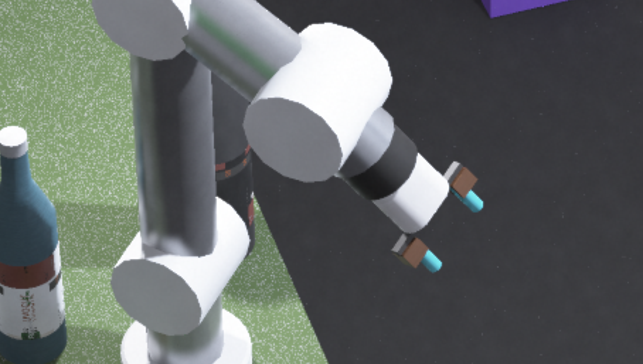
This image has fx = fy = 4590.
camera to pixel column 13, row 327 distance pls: Approx. 4.86m
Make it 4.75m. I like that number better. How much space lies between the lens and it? Approx. 4.86m
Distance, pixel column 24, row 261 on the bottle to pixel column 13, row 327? Approx. 0.1m
